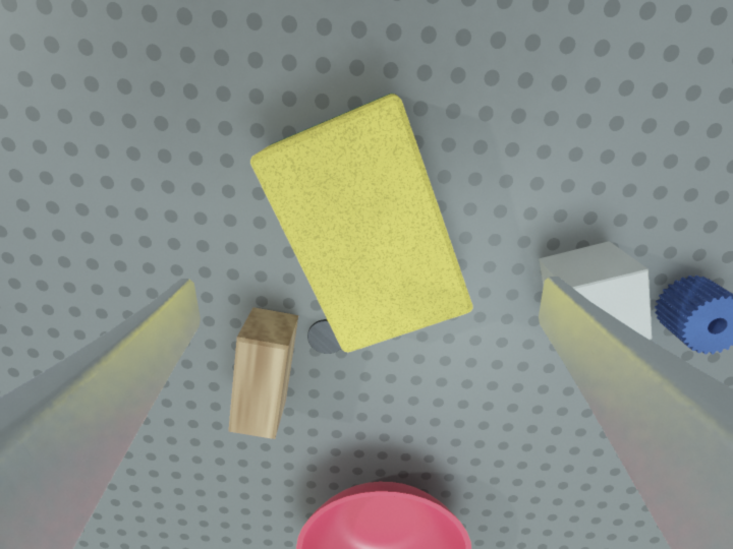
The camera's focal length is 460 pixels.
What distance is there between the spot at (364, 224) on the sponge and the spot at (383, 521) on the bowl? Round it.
19 cm
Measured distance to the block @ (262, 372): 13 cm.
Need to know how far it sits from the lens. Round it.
13 cm
